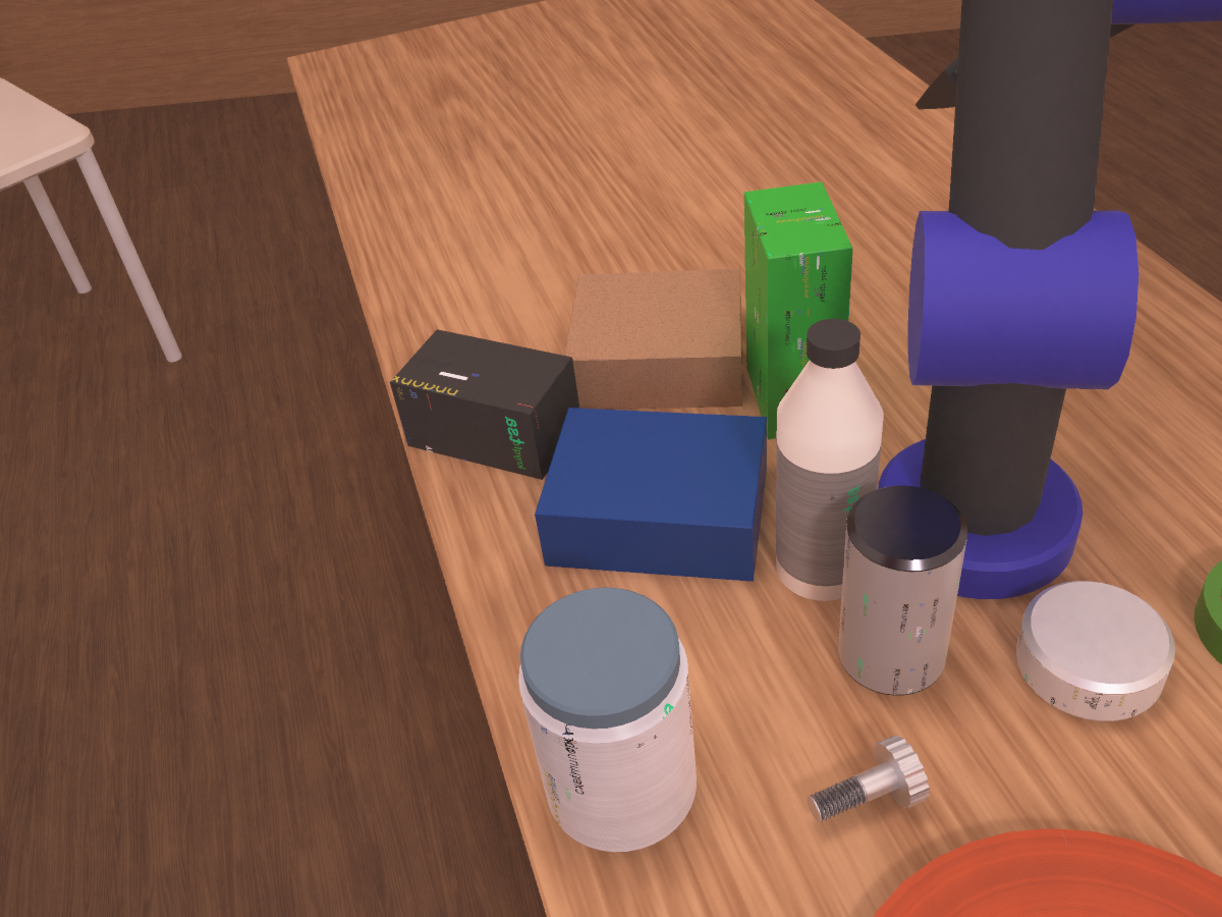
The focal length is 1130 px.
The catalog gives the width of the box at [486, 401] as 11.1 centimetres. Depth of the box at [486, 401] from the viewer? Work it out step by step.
Actual span = 11.1 cm (given)
Edge pixels: (394, 377), (563, 420)
Span in the image = sqrt((563 - 394)^2 + (420 - 377)^2) = 174 px
Distance from the camera = focal length * actual span / span in the image = 1130 * 11.1 / 174 = 72.1 cm
